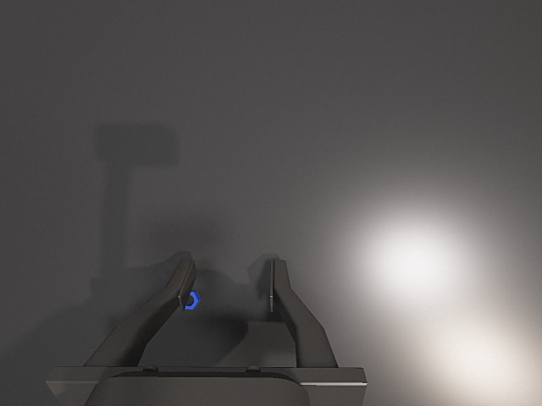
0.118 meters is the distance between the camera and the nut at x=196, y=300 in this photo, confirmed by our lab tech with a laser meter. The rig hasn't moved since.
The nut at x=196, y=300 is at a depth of 0.118 meters.
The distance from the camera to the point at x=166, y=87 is 0.141 meters.
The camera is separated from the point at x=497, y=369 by 0.104 meters.
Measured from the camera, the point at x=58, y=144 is 0.143 meters away.
